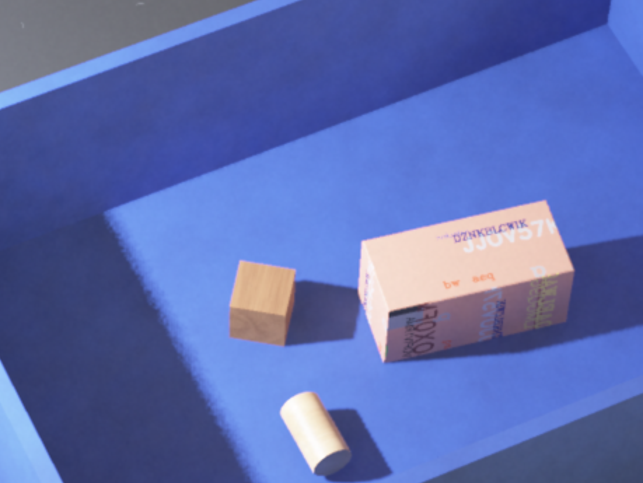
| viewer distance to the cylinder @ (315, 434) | 241 centimetres |
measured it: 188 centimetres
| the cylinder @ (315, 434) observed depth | 188 centimetres |
